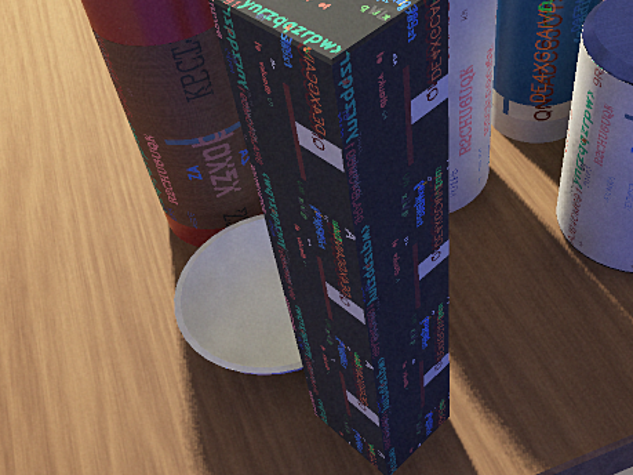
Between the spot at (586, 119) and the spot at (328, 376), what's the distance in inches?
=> 5.9 inches.
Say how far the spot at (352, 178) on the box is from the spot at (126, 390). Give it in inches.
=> 8.1 inches.
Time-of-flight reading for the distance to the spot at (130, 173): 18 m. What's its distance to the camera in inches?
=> It looks closer to 17.9 inches, so I'd double-check that 18 m.
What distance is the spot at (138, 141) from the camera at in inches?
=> 14.6 inches.
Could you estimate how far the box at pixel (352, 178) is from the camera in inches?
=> 7.6 inches.
